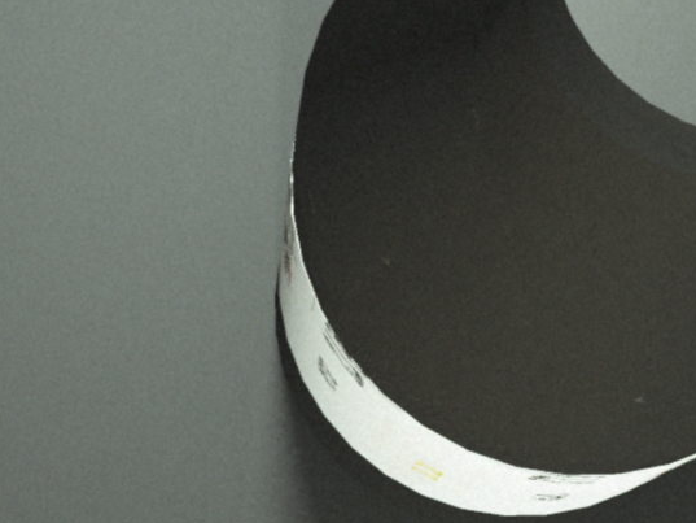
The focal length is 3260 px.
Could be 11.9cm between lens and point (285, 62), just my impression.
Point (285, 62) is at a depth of 45.3cm.
